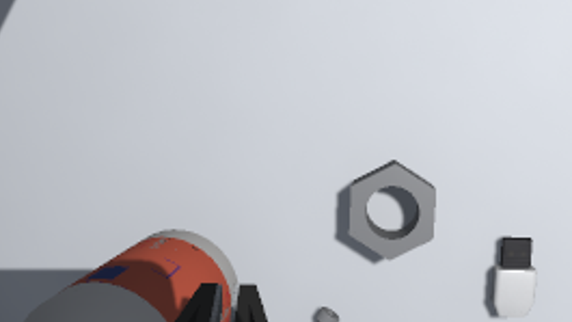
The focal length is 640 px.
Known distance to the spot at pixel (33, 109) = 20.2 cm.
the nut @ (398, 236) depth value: 17.9 cm.
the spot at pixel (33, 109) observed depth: 20.2 cm.
